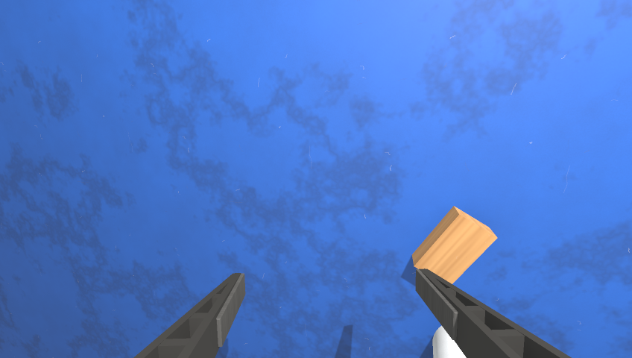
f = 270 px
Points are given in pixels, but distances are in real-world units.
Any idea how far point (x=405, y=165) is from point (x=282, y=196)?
around 4.4 in
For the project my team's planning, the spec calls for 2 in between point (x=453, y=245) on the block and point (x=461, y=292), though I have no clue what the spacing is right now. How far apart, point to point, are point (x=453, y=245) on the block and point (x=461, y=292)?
around 3.9 in
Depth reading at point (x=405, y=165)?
around 8.7 in
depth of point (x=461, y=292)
around 4.7 in
